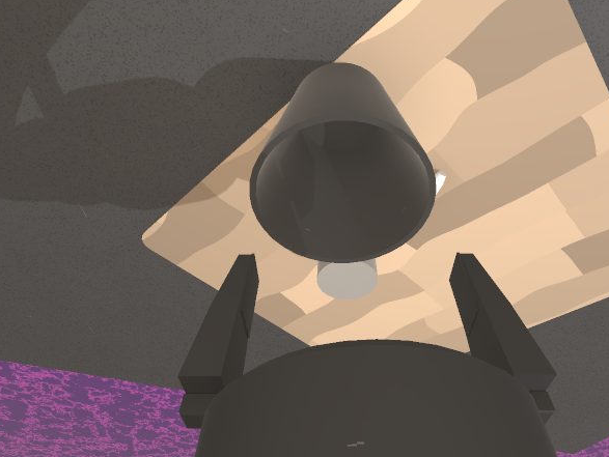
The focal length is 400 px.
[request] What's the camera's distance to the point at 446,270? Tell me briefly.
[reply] 34.3 centimetres from the camera.
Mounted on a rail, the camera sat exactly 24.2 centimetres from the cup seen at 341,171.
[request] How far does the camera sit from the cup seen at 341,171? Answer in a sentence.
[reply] The answer is 24.2 centimetres.
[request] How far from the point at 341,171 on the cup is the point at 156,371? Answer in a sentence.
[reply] It comes to 35.9 centimetres.
